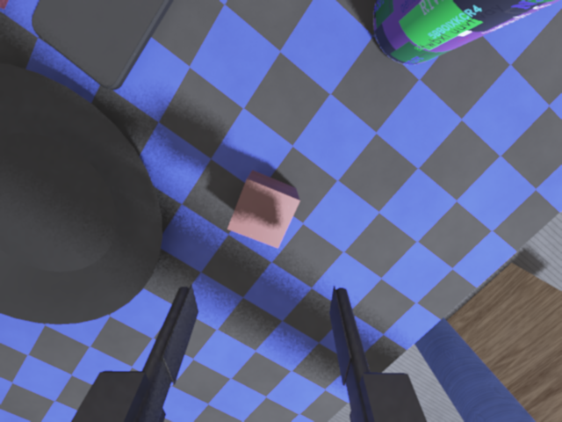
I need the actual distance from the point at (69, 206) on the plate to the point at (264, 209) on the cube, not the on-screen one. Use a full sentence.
The vector from the point at (69, 206) on the plate to the point at (264, 209) on the cube has a length of 7.2 inches.
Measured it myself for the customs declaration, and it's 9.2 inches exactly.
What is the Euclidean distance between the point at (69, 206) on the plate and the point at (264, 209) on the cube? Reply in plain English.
Straight-line distance, the point at (69, 206) on the plate to the point at (264, 209) on the cube: 9.2 inches.
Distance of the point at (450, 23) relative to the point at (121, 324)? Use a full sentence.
The Euclidean distance from the point at (121, 324) to the point at (450, 23) measures 18.6 inches.
